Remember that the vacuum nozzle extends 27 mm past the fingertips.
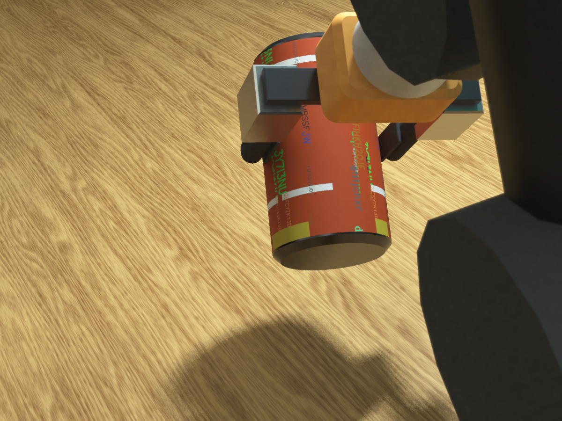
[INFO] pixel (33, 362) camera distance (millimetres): 746
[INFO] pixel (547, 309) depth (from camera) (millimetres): 288
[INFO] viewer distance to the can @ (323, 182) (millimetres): 612
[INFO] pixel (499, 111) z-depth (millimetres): 309
